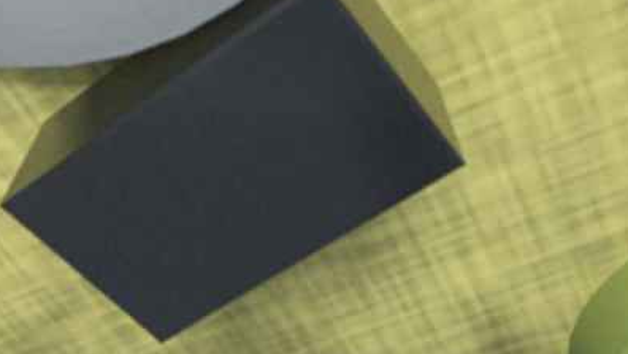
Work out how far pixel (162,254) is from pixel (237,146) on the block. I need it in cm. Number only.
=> 3.4
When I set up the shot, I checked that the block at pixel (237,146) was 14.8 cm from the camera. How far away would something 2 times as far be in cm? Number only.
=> 29.6
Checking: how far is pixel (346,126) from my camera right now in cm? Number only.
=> 14.6
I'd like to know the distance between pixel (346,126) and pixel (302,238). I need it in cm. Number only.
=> 2.8
